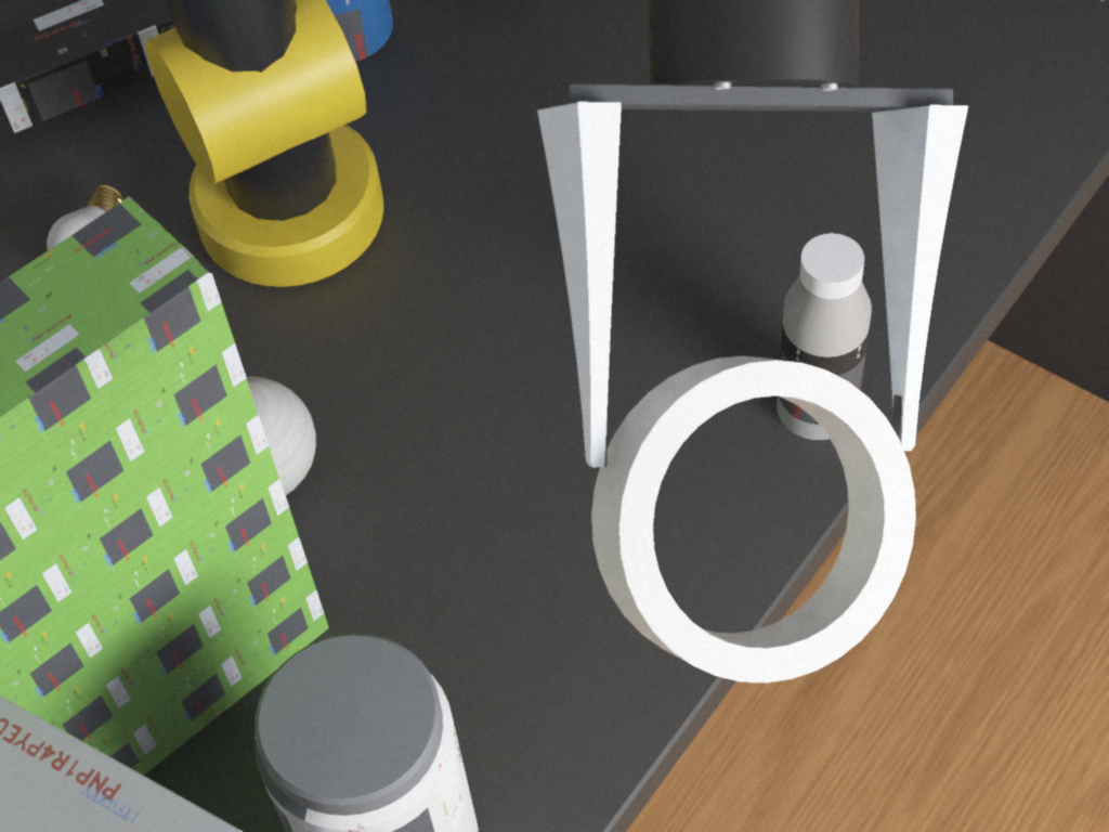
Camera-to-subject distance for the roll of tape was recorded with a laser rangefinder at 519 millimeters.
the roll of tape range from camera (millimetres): 519
